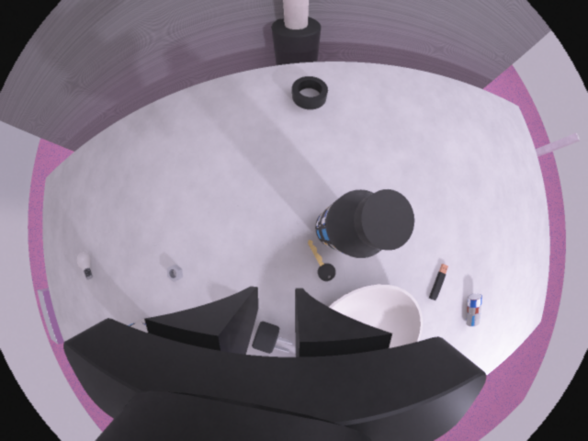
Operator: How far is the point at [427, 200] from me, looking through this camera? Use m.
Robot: 0.229 metres from the camera.
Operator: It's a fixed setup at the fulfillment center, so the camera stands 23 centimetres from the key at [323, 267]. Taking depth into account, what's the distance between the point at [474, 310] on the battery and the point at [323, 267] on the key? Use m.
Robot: Straight line: 0.269 metres.
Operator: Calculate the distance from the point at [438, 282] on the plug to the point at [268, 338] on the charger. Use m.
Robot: 0.239 metres
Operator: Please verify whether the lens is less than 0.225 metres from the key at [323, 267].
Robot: Nope.
